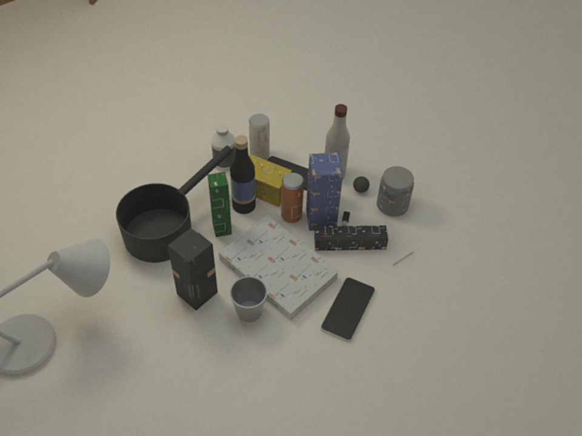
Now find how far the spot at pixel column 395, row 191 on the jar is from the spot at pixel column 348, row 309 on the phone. 1 ft
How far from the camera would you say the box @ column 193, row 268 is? 4.7 ft
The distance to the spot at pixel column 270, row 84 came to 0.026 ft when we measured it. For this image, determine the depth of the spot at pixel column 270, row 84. About 6.7 ft, going by the photo. Is 0.026 ft a typo?
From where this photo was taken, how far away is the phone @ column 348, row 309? 5.1 ft
